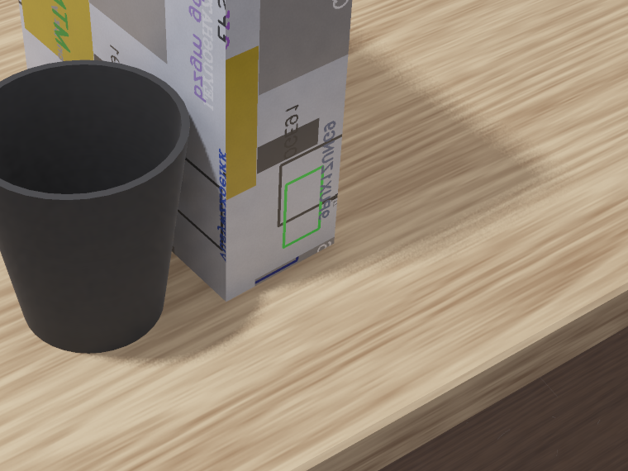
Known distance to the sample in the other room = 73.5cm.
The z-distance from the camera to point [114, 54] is 51.5cm.
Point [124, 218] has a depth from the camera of 45.3cm.
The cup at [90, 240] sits 45.5cm from the camera.
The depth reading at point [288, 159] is 50.5cm.
